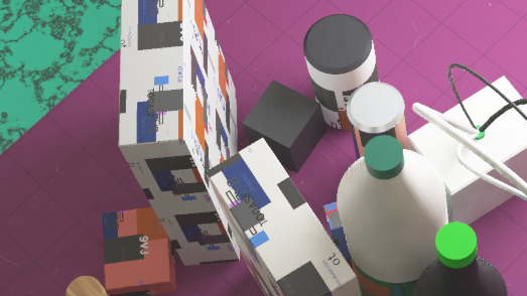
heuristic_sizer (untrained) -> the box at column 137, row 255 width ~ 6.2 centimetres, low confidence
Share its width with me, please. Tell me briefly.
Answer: 6.8 centimetres or so.
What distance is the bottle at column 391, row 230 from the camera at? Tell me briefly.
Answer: Approximately 108.6 centimetres.
